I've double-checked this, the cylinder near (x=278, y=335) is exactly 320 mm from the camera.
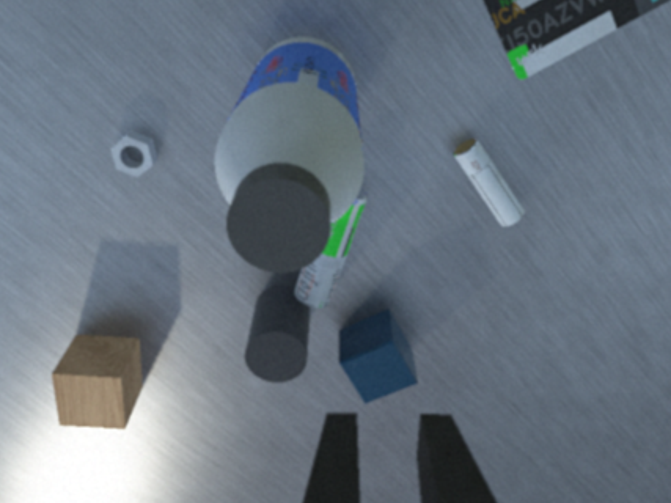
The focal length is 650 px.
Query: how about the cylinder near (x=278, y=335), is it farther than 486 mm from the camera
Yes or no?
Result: no
